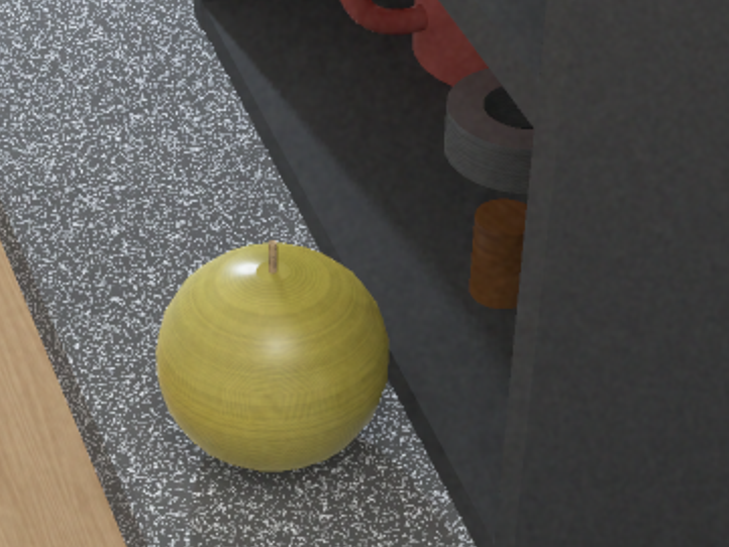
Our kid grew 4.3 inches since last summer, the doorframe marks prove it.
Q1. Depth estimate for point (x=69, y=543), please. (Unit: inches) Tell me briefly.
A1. About 68.4 inches from the camera.

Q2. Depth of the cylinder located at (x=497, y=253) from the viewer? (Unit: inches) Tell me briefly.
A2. It's about 23.3 inches away.

